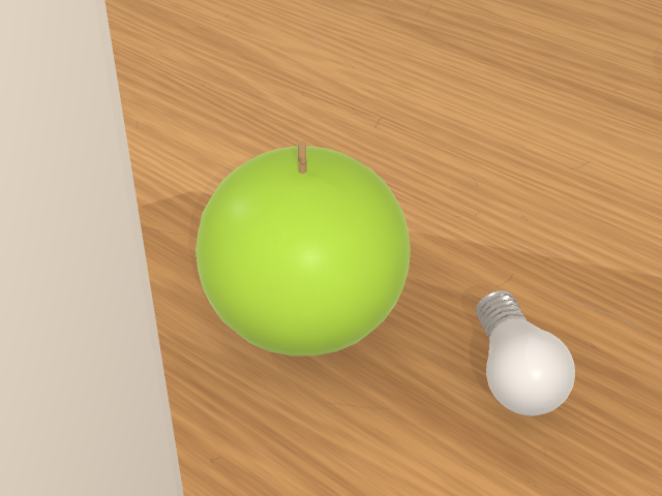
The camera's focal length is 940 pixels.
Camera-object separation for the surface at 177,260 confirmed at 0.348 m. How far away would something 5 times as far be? 1.74 m.
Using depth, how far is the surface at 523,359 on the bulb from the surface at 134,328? 0.14 m.
